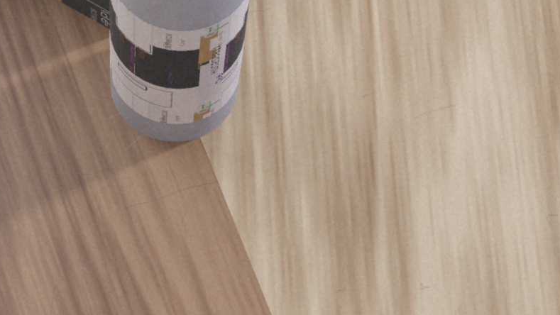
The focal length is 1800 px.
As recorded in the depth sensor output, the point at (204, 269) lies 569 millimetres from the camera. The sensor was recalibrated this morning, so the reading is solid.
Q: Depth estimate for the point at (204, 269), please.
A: 569 millimetres.
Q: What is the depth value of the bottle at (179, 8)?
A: 510 millimetres.
